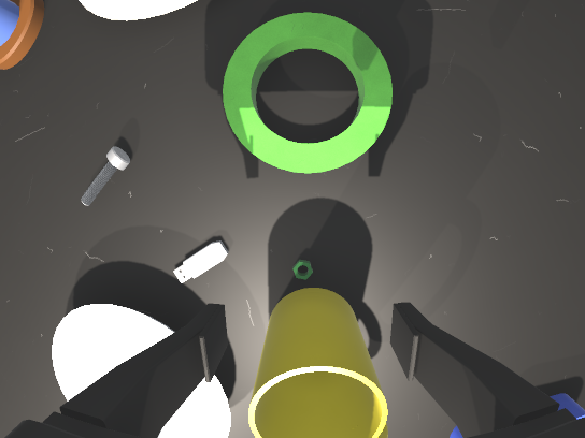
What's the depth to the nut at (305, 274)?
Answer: 0.242 m
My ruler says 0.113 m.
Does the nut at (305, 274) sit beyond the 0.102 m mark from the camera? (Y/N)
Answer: Y
